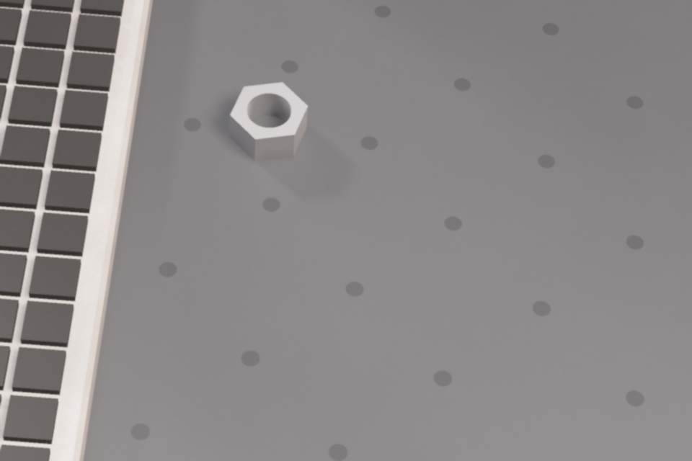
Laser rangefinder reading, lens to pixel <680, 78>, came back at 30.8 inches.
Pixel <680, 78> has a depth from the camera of 30.8 inches.
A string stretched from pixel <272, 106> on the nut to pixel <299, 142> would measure 0.7 inches.
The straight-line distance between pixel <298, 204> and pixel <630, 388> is 5.5 inches.
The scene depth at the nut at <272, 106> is 29.7 inches.
